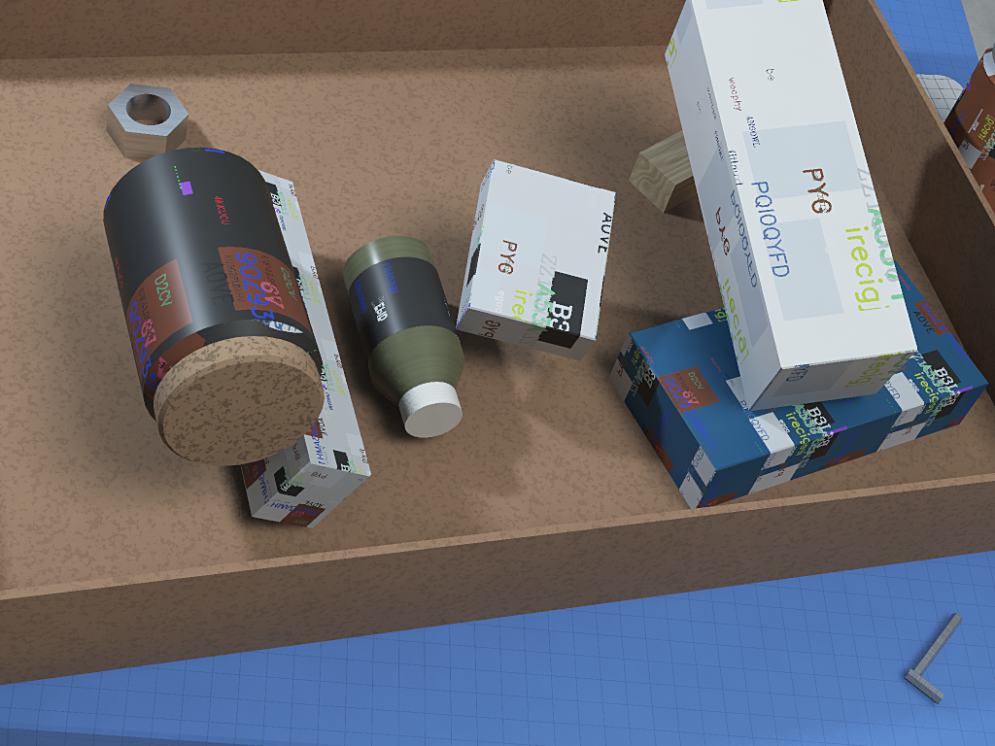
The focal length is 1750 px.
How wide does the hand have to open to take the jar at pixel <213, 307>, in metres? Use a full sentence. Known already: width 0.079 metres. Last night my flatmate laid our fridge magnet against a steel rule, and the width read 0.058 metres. Measured across, the jar at pixel <213, 307> comes to 0.079 metres.
